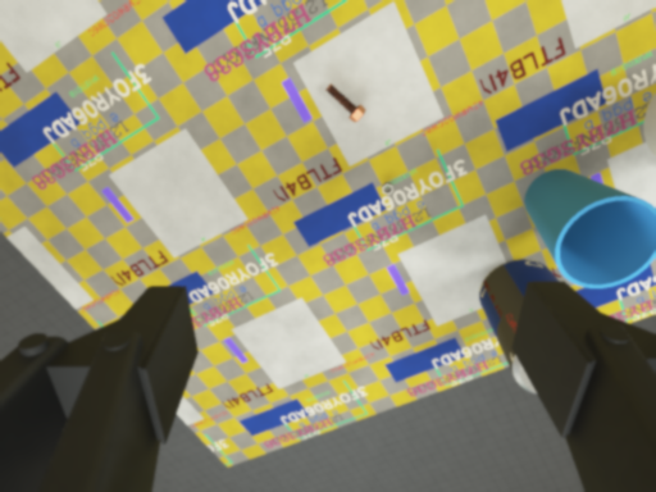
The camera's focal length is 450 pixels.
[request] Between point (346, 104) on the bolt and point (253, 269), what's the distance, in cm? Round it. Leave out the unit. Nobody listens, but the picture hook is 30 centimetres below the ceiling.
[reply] 19
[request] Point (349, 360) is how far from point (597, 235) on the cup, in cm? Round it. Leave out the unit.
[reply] 27
